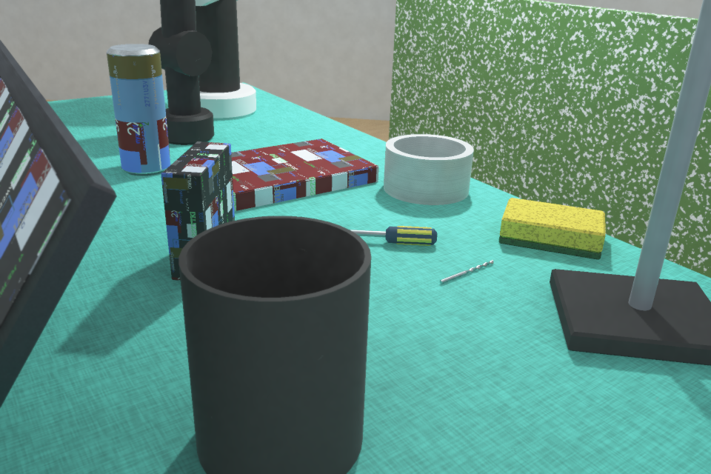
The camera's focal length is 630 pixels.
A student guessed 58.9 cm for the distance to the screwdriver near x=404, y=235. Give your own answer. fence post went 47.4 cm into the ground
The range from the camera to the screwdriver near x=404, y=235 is 55.2 cm.
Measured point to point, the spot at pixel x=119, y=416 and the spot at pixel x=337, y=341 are 15.2 cm apart.
